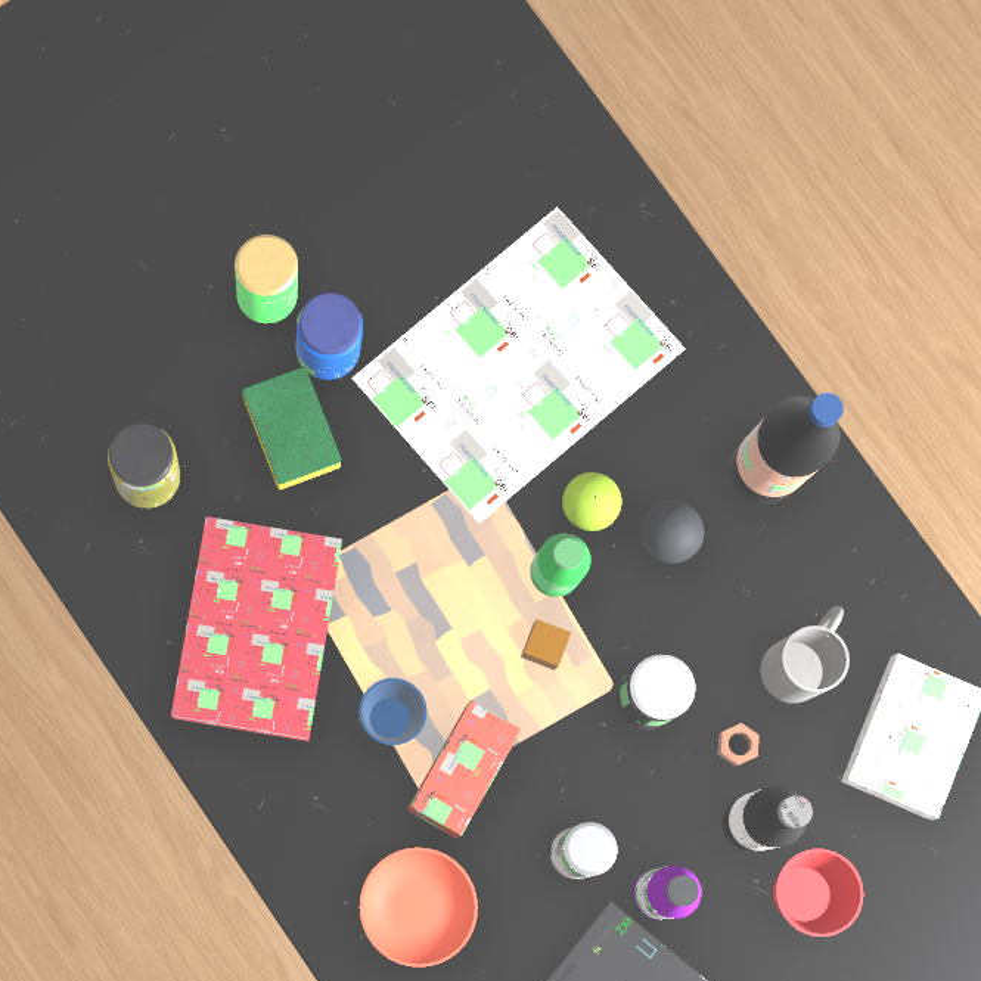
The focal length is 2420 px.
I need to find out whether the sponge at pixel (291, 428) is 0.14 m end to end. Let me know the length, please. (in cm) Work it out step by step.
Distance ≈ 257.6 cm
Endpoints: (272, 378), (311, 477)
Apparent size = √((311 - 272)² + (477 - 378)²) = 106 px
Physical size = distance · apparent size / focal length = 257.6 · 106 / 2420 = 11.3 cm
